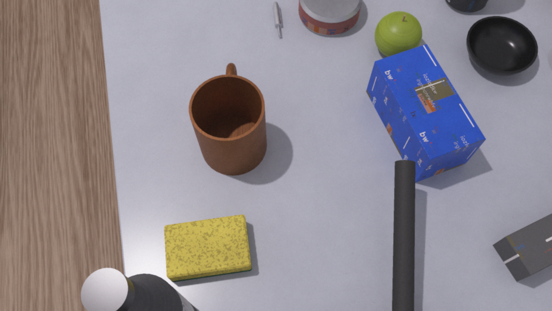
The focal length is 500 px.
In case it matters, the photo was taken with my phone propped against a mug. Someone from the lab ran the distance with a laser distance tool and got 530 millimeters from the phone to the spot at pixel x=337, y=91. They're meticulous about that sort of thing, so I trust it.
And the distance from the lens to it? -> According to the information above, 530 millimeters.
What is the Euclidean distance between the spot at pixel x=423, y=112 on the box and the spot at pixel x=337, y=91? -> 105 millimeters
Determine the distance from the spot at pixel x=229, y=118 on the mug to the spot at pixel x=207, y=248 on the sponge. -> Straight line: 141 millimeters.
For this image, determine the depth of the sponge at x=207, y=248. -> The camera is 439 millimeters from the sponge at x=207, y=248.
